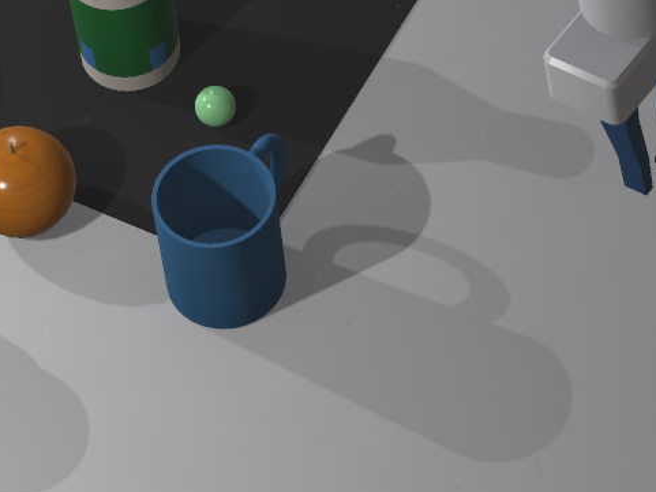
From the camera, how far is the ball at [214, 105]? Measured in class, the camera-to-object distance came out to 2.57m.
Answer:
2.57m.
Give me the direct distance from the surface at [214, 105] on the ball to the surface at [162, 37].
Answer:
0.06m.
